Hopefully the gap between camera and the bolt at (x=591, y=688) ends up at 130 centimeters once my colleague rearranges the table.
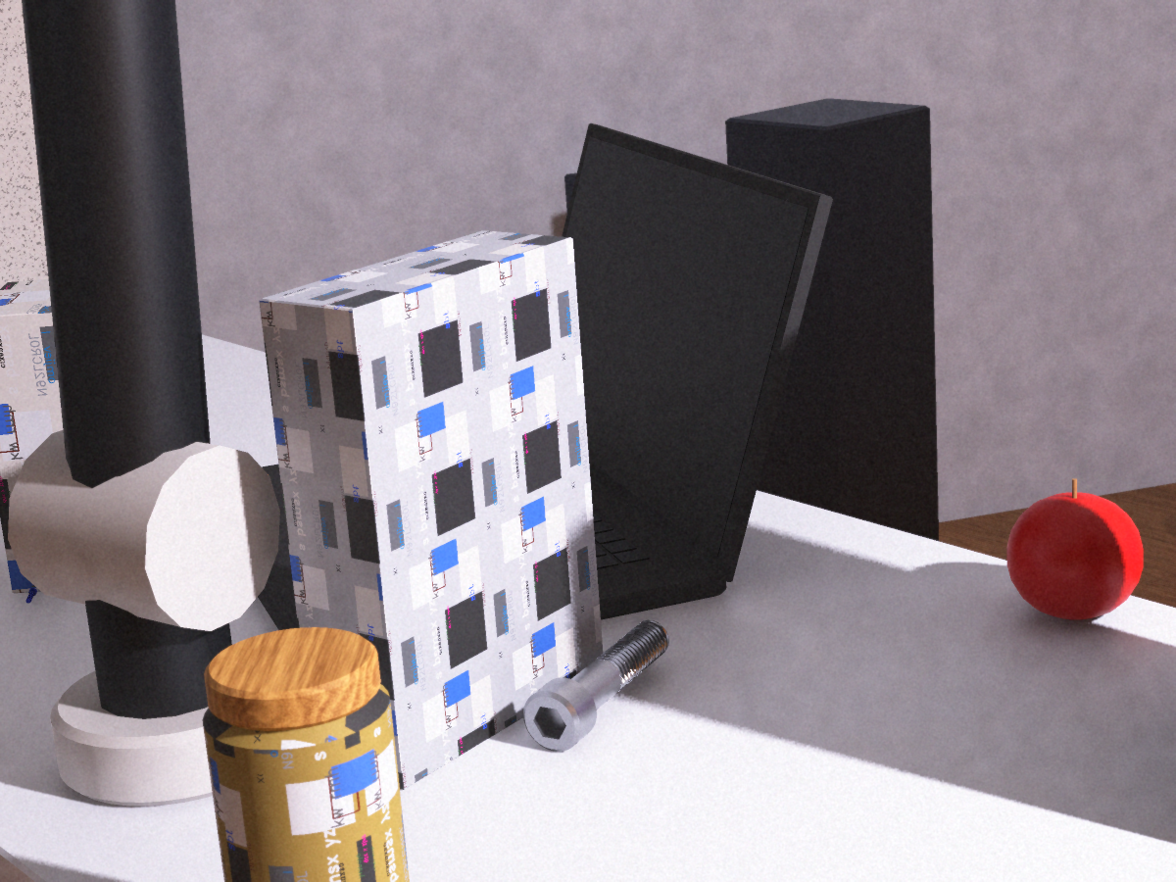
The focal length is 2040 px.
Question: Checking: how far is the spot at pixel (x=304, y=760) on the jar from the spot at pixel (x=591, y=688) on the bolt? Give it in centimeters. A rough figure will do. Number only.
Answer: 28

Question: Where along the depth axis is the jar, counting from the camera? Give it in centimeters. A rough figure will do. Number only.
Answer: 72

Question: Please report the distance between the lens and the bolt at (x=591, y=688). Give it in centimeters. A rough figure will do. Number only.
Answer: 98

